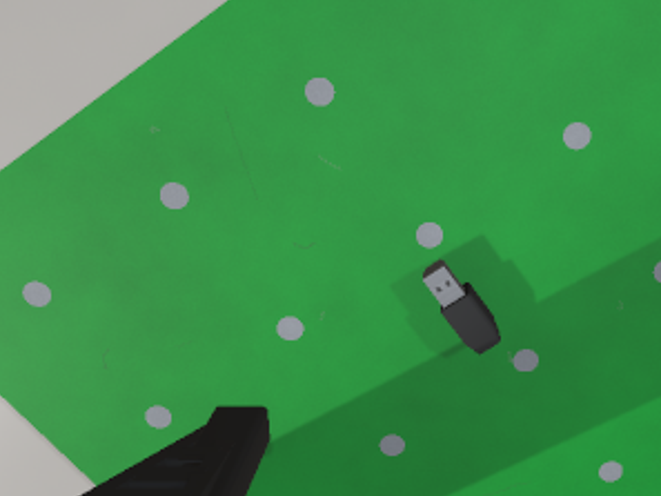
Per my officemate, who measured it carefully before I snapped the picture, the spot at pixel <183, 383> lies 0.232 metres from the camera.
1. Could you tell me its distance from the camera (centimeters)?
23.2 cm
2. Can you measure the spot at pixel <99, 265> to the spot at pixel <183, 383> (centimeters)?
About 4.8 cm
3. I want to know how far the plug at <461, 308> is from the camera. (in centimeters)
About 19.4 cm
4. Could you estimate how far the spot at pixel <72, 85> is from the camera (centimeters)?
About 20.1 cm
